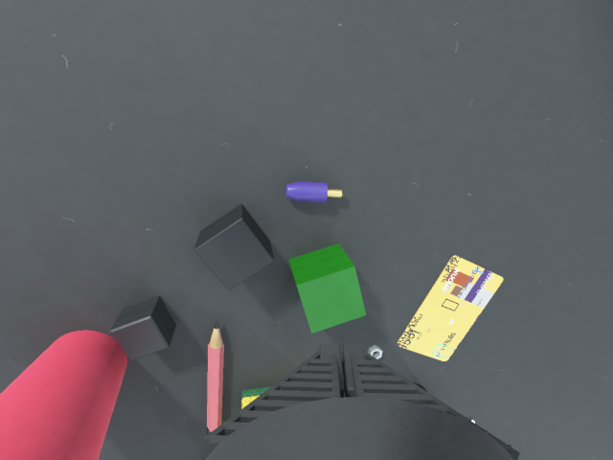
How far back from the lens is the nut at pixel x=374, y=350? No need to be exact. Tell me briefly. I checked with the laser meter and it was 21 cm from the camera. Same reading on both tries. The stated value is 21 cm.
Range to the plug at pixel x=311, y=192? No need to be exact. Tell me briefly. It's 16 cm away.
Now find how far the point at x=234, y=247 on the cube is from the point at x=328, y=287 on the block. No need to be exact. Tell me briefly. It comes to 5 cm.
